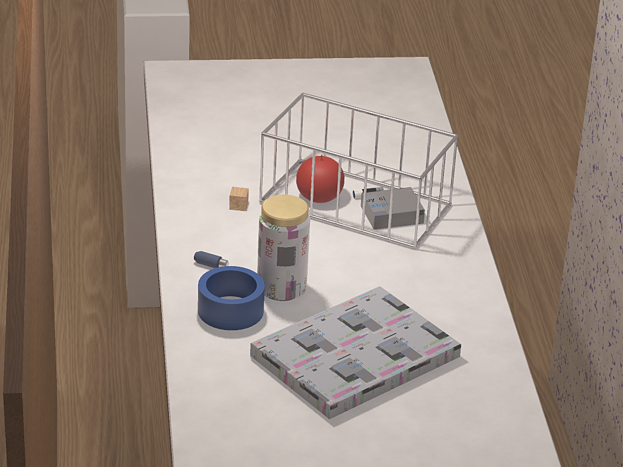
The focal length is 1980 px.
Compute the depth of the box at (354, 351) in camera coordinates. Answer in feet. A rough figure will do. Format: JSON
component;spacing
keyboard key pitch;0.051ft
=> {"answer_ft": 9}
